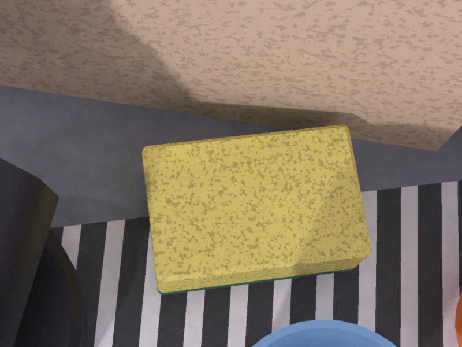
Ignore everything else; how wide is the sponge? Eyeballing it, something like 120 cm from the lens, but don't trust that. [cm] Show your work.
Depth ≈ 38.0 cm
Edge pixels: (149, 221), (361, 196)
Span in the image = √((361 - 149)² + (221 - 196)²) = 213 px
Focal length ≈ 850 px
Actual span = depth × span in the image / focal length = 38.0 × 213 / 850 = 9.5 cm
